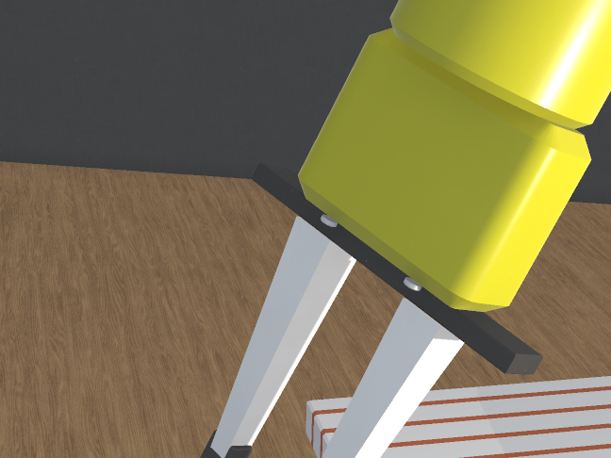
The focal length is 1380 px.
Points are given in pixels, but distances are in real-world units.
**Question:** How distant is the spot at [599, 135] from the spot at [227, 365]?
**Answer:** 1.576 metres.

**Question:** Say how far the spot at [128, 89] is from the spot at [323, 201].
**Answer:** 3.929 metres.

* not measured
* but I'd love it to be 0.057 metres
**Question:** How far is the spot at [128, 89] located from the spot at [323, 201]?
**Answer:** 3.929 metres.

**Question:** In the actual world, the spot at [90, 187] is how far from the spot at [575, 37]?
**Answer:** 3.909 metres.

